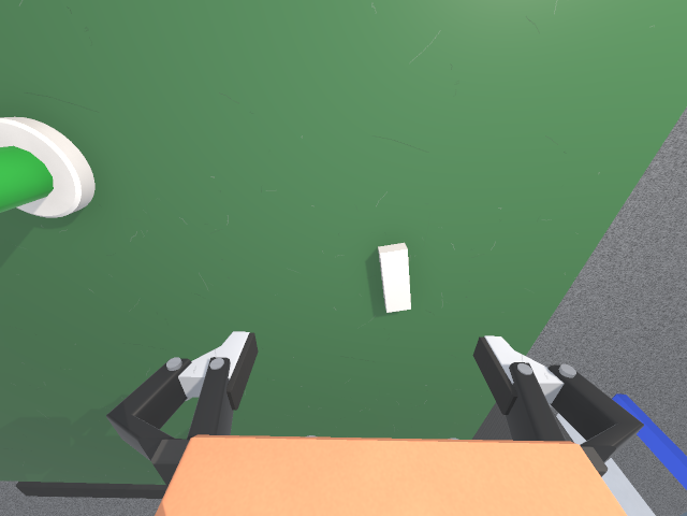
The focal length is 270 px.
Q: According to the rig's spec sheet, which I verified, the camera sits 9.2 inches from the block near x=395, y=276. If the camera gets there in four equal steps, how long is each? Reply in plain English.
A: That comes to 2.3 inches.
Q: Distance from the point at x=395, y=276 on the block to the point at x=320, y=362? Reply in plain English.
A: Straight line: 5.5 inches.
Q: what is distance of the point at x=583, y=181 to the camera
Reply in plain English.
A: 8.2 inches from the camera.
